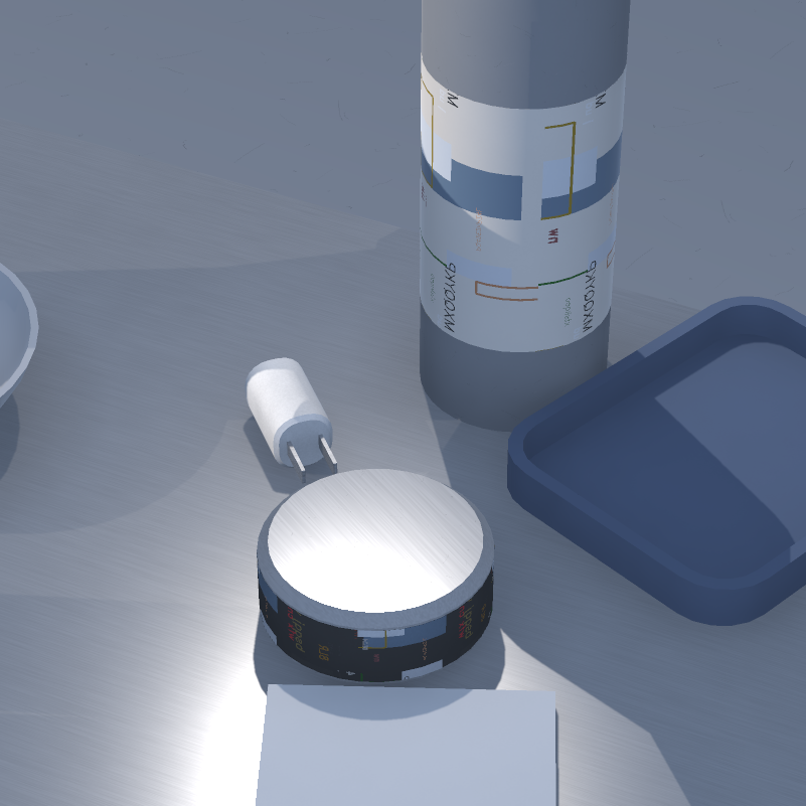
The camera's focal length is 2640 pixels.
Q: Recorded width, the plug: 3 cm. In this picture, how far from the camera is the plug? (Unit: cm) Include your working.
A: Physical size ≈ 3.0 cm, as given
Edge pixels: (263, 435), (322, 406)
Apparent size = sqrt((322 - 263)^2 + (435 - 406)^2) = 66 px
Depth = focal length * physical size / apparent size = 2640 * 3.0 / 66 = 120.0 cm
